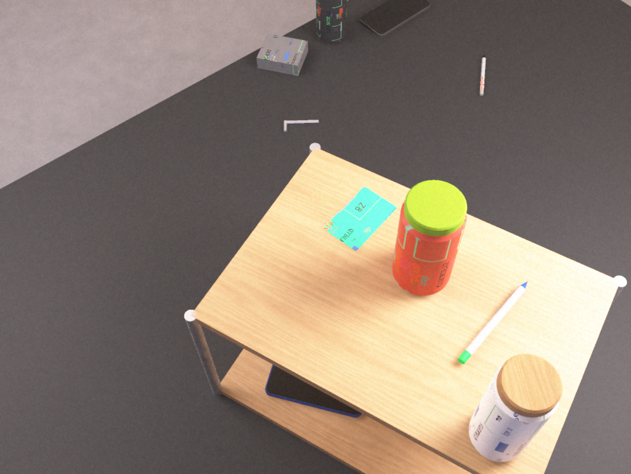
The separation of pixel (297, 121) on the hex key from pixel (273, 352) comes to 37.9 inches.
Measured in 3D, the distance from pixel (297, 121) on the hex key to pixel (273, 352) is 37.9 inches.
